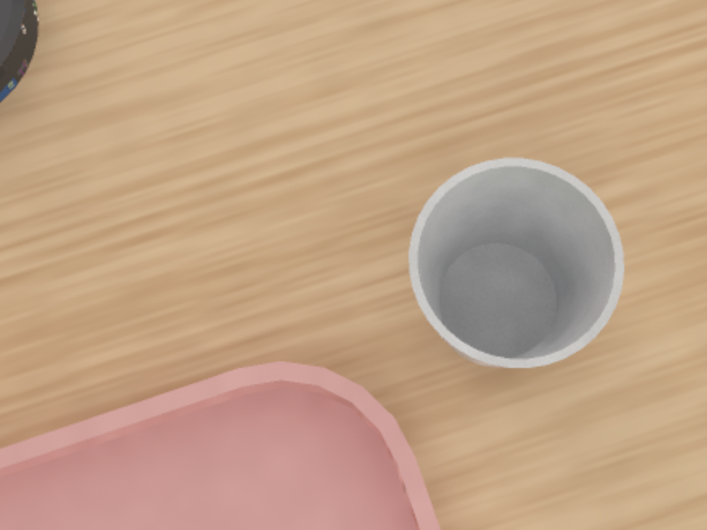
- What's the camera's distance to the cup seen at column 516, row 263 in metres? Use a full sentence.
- The cup seen at column 516, row 263 has a depth from the camera of 0.6 m.
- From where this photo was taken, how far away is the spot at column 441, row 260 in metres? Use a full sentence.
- Along the camera's viewing axis, the spot at column 441, row 260 is 0.582 m out.
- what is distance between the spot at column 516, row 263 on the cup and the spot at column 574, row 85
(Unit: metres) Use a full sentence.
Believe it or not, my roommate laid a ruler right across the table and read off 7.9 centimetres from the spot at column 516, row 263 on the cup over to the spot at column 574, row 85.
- A straight line from the spot at column 516, row 263 on the cup to the spot at column 574, row 85 would be 0.079 m long.
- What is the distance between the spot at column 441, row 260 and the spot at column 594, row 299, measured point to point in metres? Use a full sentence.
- The 3D distance between the spot at column 441, row 260 and the spot at column 594, row 299 comes to 0.066 m.
